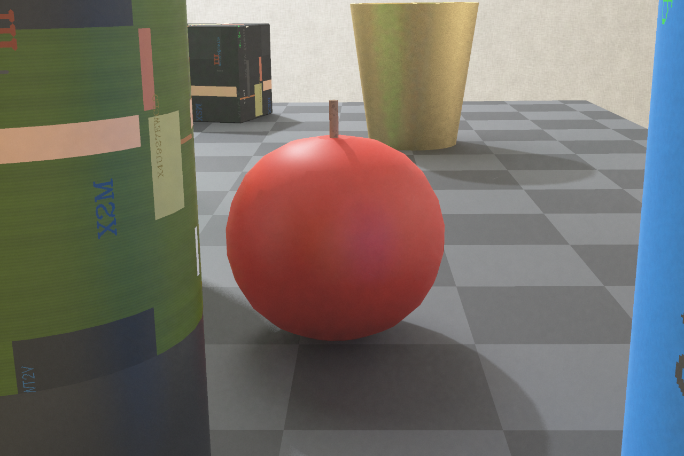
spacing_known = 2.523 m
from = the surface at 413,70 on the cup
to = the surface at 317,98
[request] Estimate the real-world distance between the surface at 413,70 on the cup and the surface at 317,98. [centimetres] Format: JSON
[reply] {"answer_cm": 252.3}
